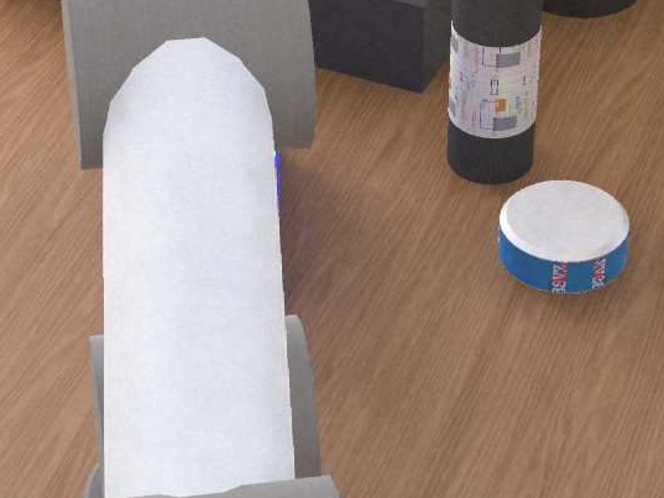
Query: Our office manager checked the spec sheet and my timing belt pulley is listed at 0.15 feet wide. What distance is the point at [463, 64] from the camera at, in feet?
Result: 5.9 feet
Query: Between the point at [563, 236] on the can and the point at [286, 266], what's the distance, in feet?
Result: 0.6 feet
